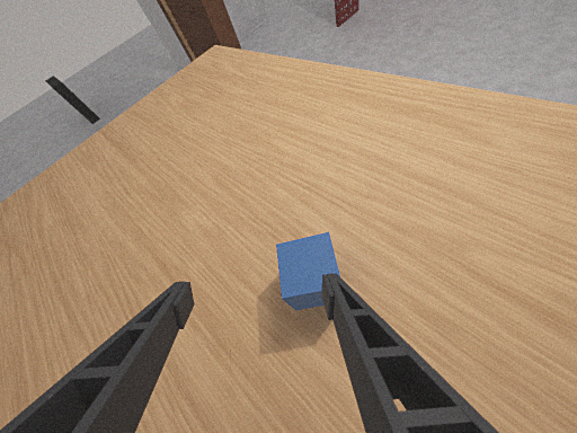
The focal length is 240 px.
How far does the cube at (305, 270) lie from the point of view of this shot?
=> 0.194 metres
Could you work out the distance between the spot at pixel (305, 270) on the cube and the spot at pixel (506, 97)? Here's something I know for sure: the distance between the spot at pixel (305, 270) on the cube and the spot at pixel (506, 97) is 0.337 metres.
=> 0.337 metres
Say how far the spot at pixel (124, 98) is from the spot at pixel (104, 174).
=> 2.441 metres
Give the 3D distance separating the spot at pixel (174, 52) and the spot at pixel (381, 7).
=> 1.807 metres
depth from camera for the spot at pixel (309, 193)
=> 0.297 metres
